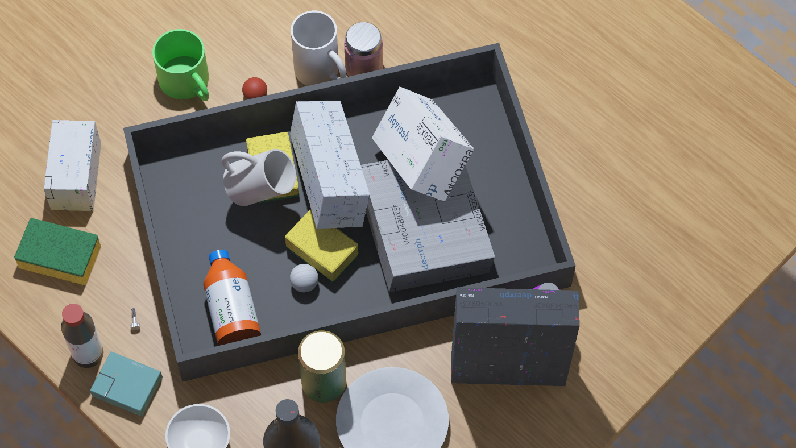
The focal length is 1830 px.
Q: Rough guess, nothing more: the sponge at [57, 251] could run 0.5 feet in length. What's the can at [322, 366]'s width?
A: About 0.2 feet.
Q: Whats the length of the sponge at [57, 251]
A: 0.4 feet, roughly.
